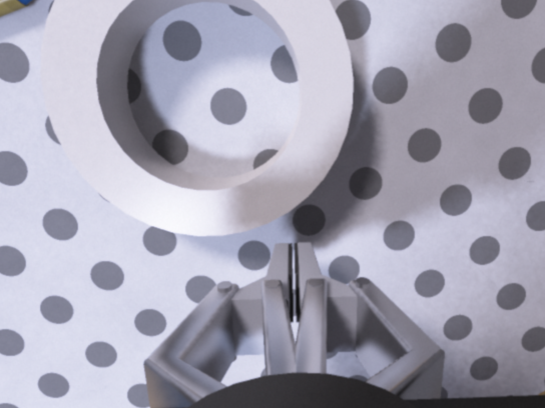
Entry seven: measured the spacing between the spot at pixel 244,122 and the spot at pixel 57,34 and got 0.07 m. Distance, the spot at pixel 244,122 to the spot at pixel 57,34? 0.07 m
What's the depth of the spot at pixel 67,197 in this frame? approx. 0.15 m
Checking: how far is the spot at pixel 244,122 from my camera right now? approx. 0.14 m
